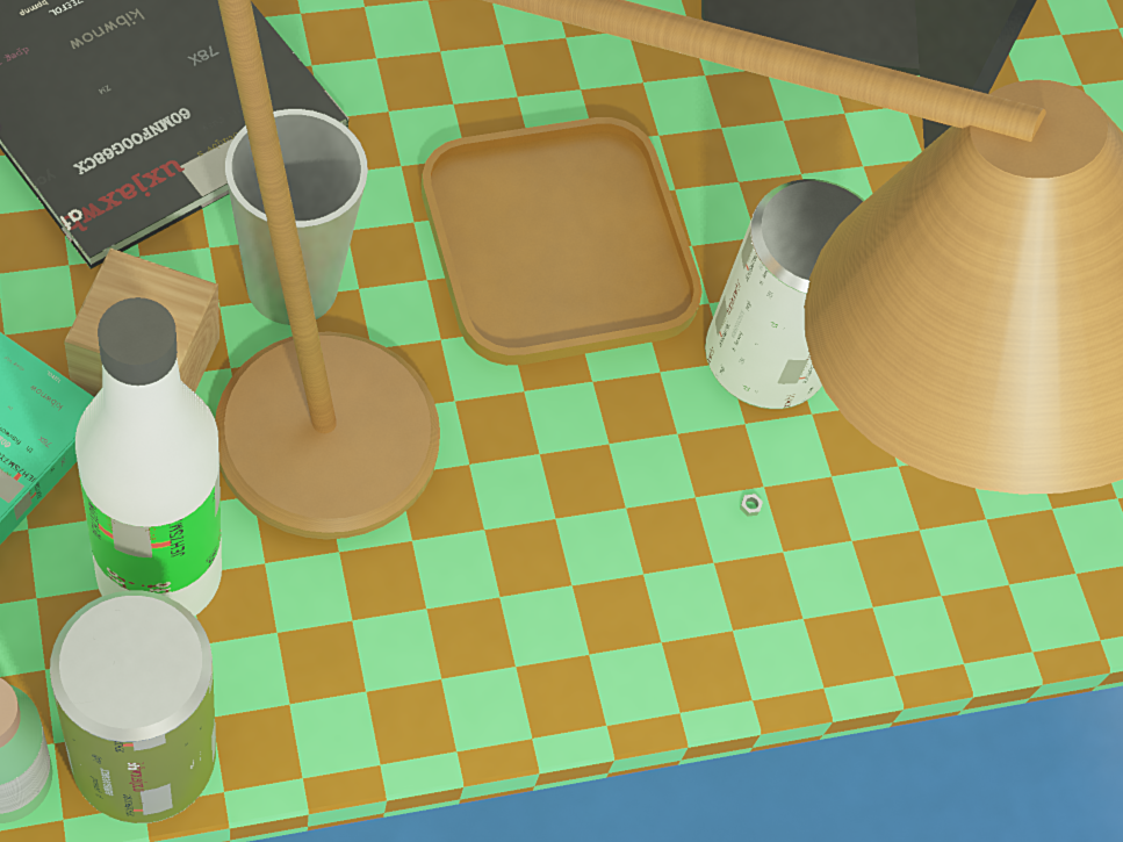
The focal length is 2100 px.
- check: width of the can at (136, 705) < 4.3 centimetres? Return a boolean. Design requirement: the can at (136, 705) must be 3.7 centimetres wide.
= False.
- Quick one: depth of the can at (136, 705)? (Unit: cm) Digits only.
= 85.1
